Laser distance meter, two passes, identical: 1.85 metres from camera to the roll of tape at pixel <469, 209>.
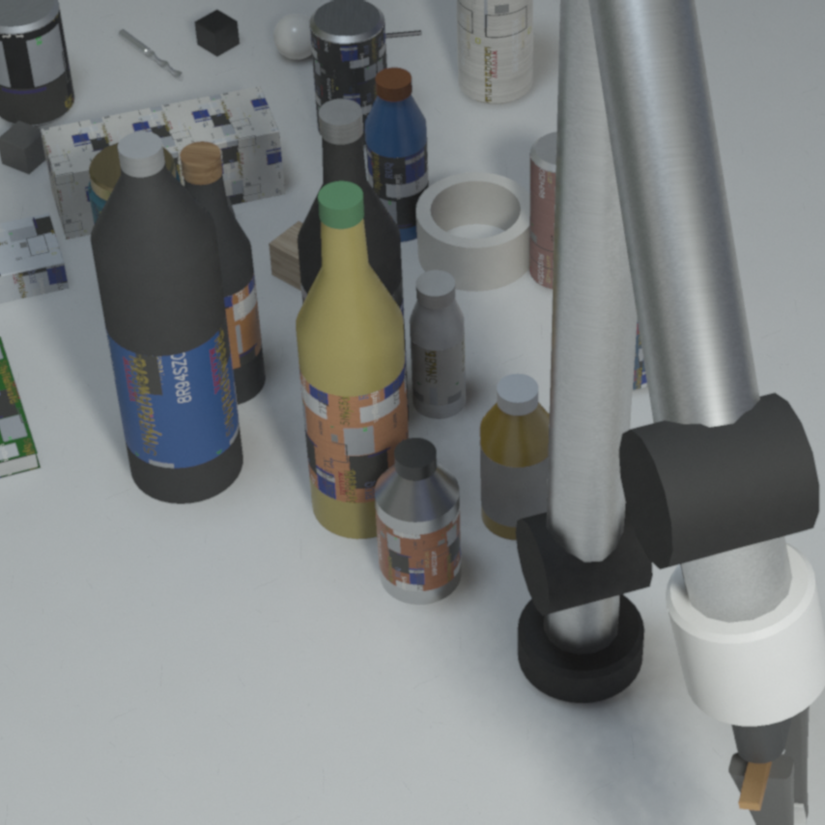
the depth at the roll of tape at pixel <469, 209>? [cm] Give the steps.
Depth = 185.0 cm (as stated)
Answer: 185.0 cm
